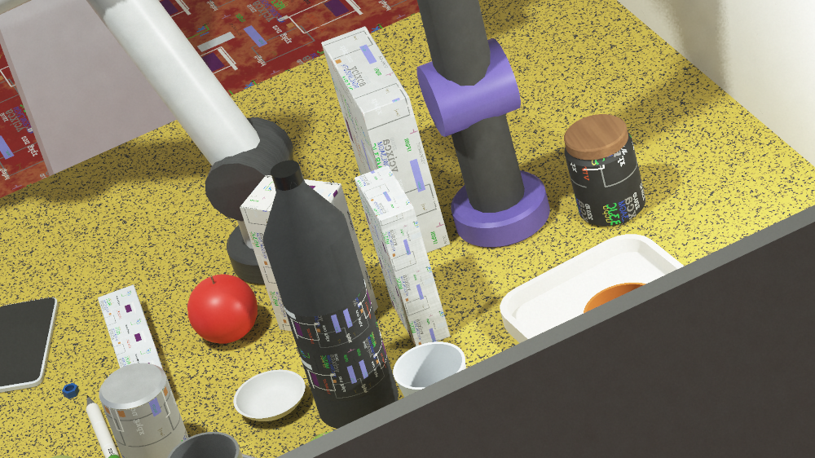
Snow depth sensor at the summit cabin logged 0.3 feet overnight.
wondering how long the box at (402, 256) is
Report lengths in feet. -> 0.6 feet.
